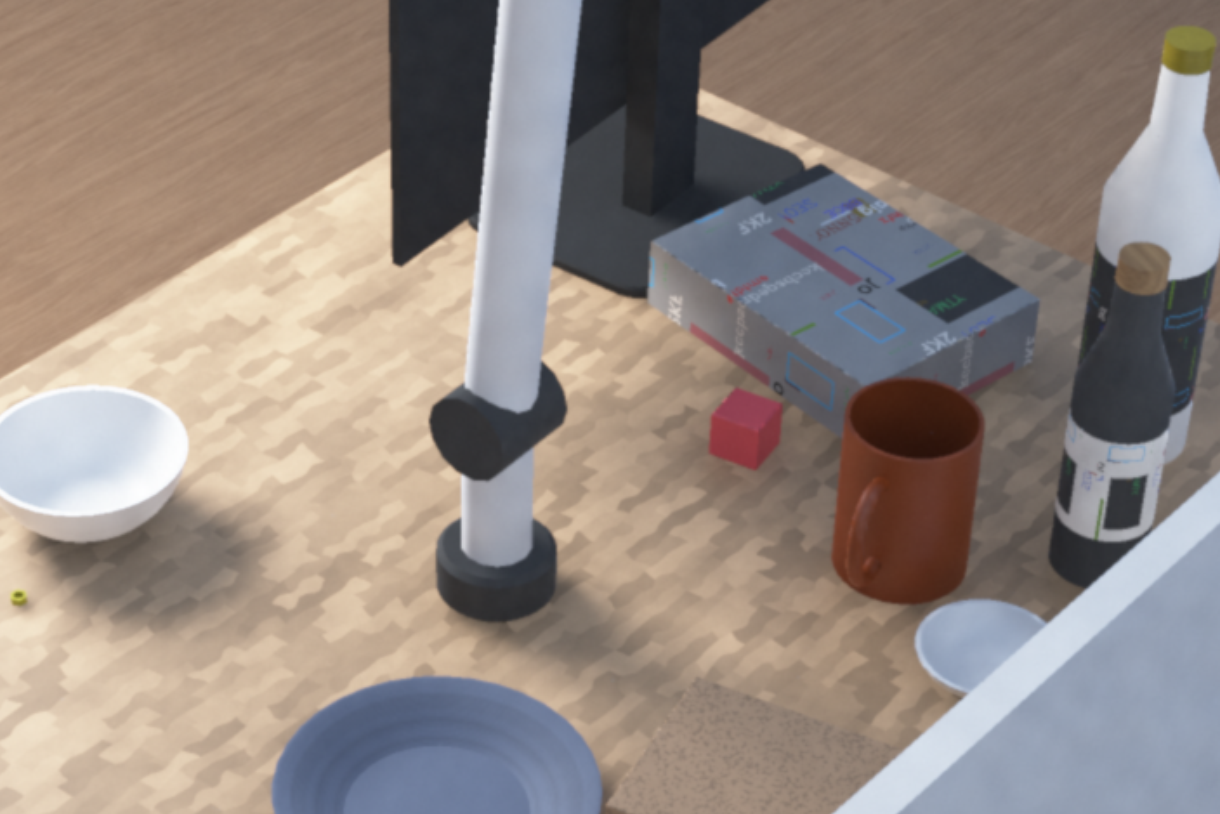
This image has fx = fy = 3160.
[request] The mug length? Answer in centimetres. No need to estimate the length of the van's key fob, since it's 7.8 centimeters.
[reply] 14
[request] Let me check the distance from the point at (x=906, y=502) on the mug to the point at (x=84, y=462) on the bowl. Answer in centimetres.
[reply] 53
